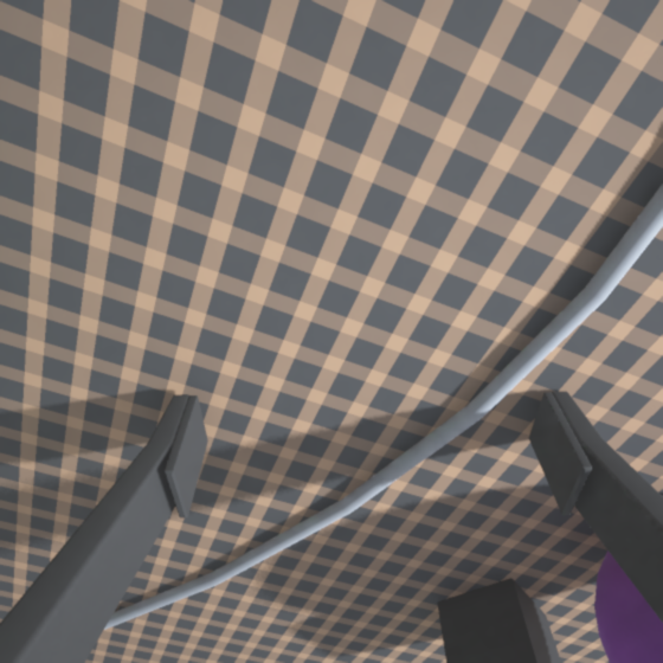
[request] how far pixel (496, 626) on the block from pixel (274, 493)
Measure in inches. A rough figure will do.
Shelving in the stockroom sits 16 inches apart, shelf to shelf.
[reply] 4
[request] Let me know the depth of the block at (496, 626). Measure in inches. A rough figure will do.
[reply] 7
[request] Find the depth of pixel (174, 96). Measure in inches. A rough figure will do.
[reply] 4
